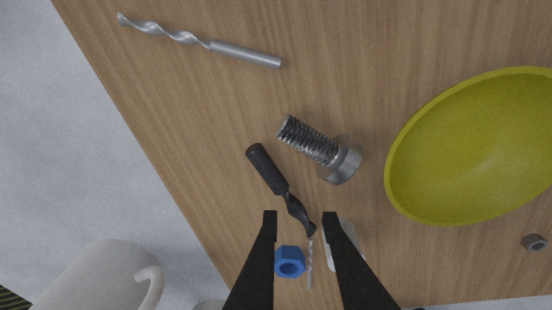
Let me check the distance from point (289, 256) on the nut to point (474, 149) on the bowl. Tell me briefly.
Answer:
~15 cm
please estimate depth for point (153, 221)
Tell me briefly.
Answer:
That's 18.5 cm.
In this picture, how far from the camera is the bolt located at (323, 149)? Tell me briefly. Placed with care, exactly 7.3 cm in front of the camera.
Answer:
The stated value is 7.3 cm.
